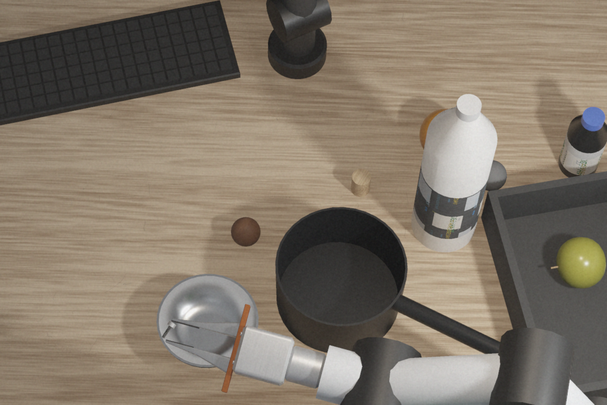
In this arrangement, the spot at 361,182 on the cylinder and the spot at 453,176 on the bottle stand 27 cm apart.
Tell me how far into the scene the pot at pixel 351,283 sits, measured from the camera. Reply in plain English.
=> That's 275 cm.
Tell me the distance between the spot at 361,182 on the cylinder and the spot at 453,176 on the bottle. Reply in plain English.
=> The answer is 27 cm.
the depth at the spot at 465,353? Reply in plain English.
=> 271 cm from the camera.
